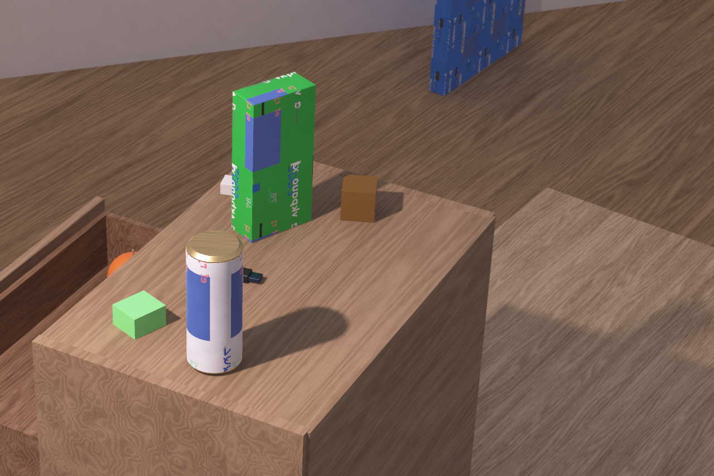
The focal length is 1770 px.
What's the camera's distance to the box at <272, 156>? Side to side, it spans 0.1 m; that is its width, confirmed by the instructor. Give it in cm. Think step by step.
True size ~ 10.0 cm (your figure)
Endpoints: (232, 156), (313, 158)
Apparent size = sqrt((313 - 232)**2 + (158 - 156)**2) = 81 px
Depth = focal length * true size / apparent size = 1770 * 10.0 / 81 = 218.5 cm
